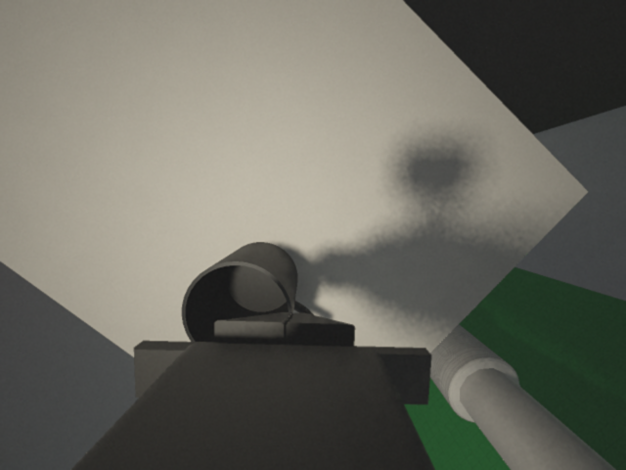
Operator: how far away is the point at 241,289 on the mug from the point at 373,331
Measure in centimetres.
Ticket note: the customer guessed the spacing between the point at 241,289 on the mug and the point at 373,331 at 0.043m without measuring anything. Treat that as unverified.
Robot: 17.4 centimetres
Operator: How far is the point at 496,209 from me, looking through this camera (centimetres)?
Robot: 28.5 centimetres
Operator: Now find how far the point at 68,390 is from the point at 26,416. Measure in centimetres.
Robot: 27.5 centimetres
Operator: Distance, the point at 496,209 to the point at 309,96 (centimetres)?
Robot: 25.6 centimetres
